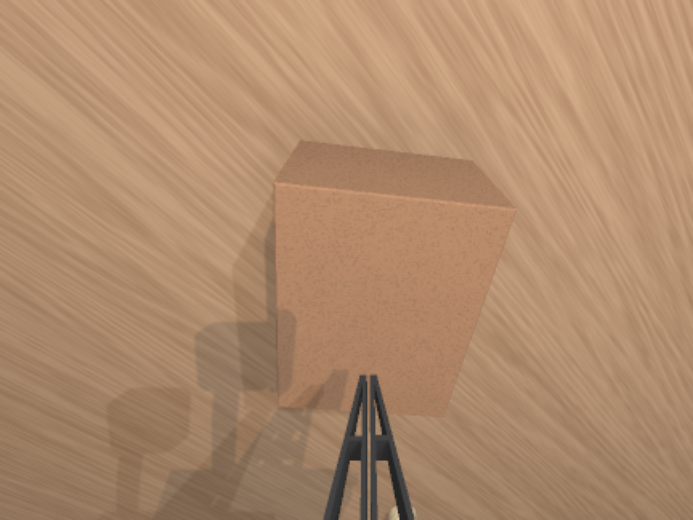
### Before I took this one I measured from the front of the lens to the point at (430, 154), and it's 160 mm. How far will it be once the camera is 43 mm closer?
That comes to 117 mm.

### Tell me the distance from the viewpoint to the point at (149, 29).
143 mm.

